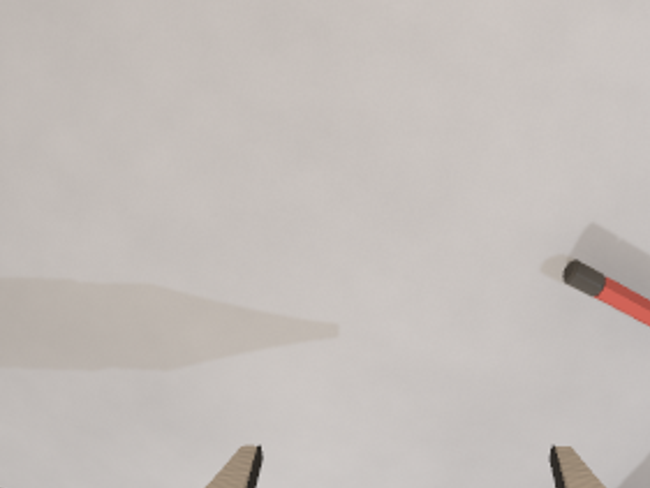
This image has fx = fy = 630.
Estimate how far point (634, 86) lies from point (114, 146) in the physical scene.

~15.4 cm

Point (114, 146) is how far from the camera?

~18.5 cm

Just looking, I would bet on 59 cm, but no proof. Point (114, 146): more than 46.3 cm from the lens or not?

no

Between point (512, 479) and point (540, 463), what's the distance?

~1.4 cm

